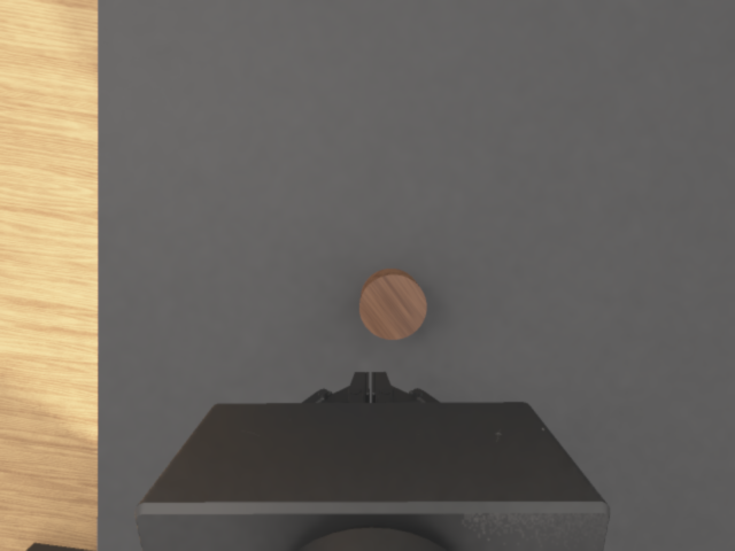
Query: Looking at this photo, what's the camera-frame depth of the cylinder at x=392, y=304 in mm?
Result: Approx. 199 millimeters.
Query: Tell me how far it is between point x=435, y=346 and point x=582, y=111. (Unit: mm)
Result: Approx. 175 millimeters.
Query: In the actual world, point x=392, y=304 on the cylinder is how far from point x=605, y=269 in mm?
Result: Approx. 148 millimeters.
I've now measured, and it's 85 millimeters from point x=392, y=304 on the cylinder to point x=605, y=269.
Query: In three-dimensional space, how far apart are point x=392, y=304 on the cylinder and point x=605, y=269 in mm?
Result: 85 millimeters.
